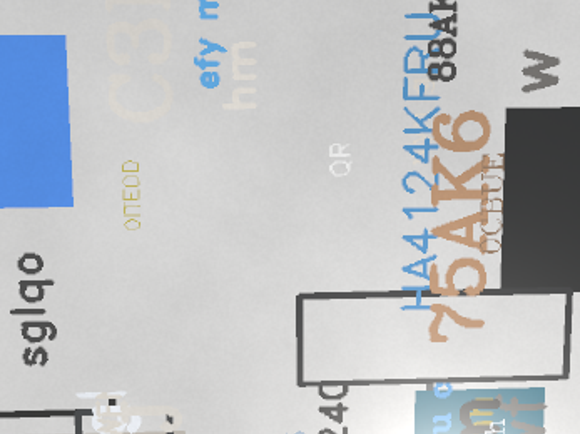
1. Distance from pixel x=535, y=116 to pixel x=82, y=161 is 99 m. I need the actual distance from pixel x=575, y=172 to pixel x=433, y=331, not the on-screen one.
48 millimetres
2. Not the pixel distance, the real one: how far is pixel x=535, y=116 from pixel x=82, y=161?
It looks closer to 99 millimetres, so I'd double-check that 99 m.
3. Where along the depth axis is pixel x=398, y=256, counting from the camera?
198 millimetres
